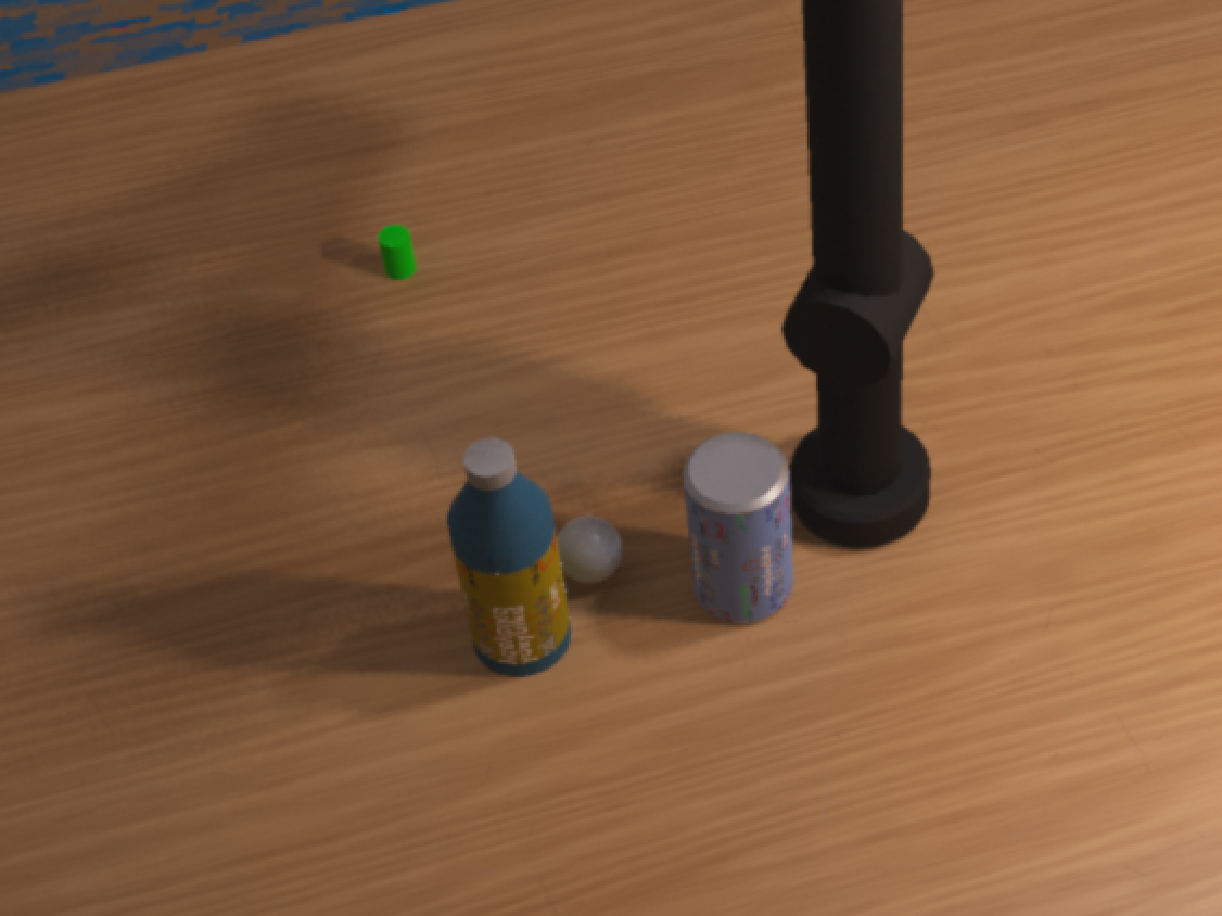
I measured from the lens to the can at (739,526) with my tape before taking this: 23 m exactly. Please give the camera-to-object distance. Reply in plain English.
That 23 m doesn't fit this picture. I'd estimate 1.48 m.
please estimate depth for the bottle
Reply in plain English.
1.44 m, roughly.
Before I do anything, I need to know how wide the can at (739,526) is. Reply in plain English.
Around 0.06 m, I'd say.
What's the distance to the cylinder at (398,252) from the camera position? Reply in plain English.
Roughly 1.75 m.
